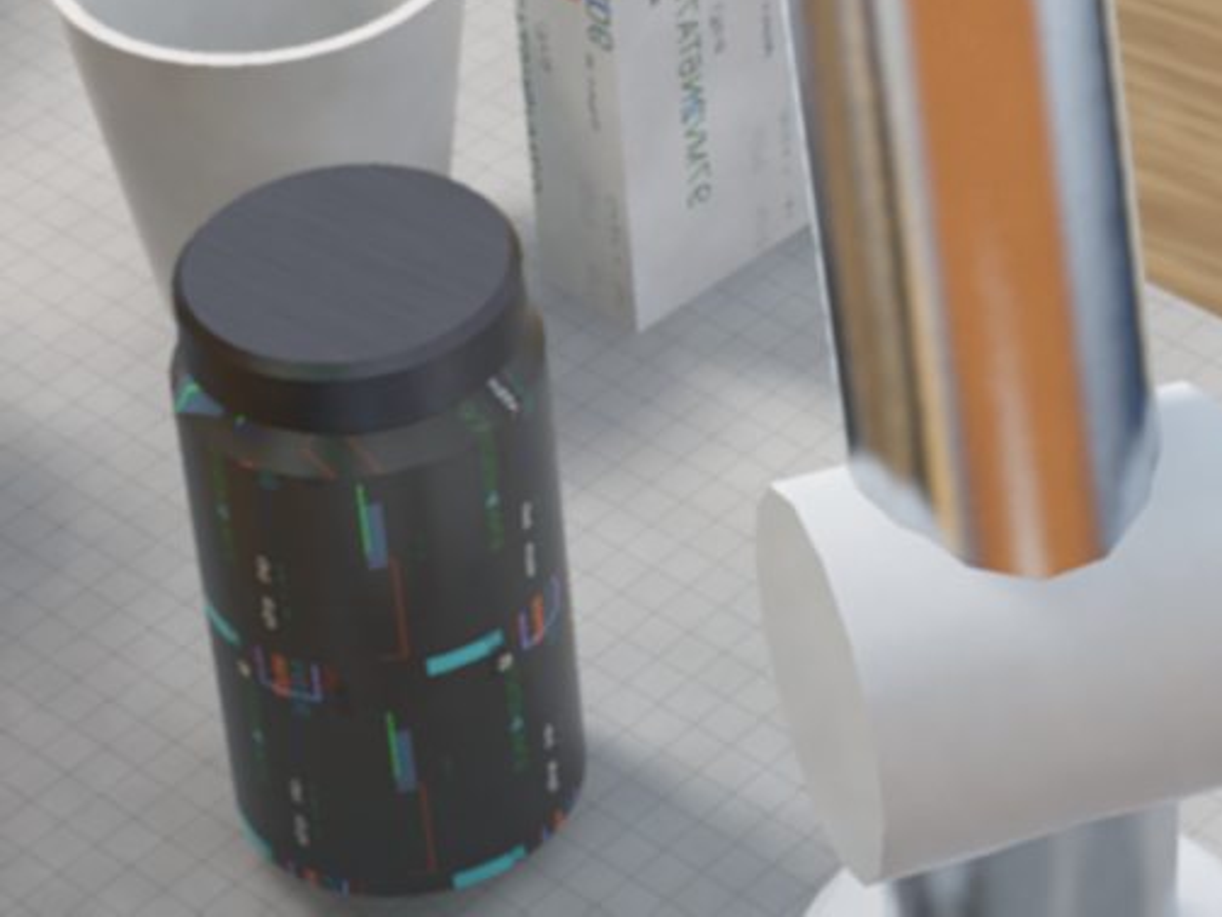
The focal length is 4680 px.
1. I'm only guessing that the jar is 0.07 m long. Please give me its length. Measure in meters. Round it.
My estimate is 0.13 m.
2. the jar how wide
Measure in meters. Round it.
The jar: about 0.06 m.
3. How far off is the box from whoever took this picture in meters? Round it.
About 0.91 m from the camera.
